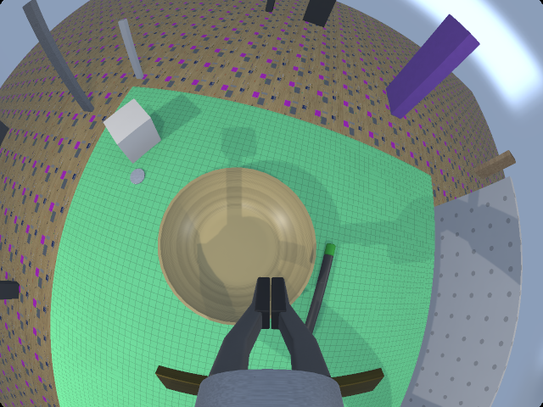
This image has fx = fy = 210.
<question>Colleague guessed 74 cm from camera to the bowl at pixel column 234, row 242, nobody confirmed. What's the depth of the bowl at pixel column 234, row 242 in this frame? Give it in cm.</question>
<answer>Maybe 22.9 cm.</answer>
